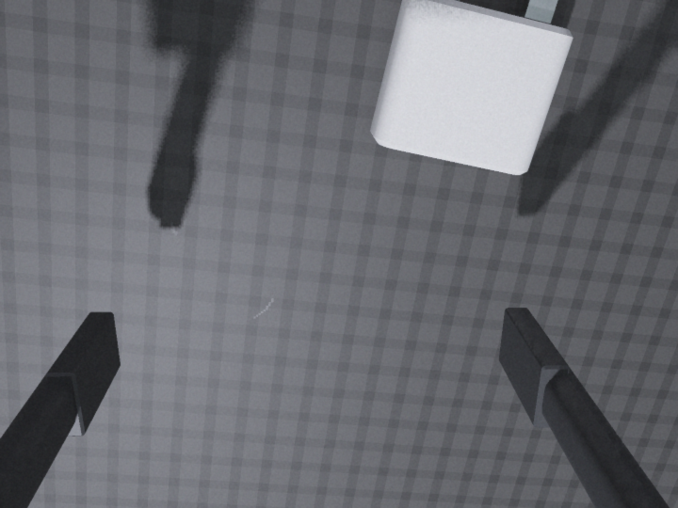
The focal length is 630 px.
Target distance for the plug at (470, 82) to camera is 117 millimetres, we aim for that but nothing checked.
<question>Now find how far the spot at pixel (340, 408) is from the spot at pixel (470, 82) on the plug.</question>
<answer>103 millimetres.</answer>
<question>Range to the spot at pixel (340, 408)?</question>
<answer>191 millimetres.</answer>
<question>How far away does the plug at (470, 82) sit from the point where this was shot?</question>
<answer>142 millimetres.</answer>
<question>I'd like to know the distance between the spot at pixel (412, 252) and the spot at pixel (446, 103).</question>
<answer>46 millimetres.</answer>
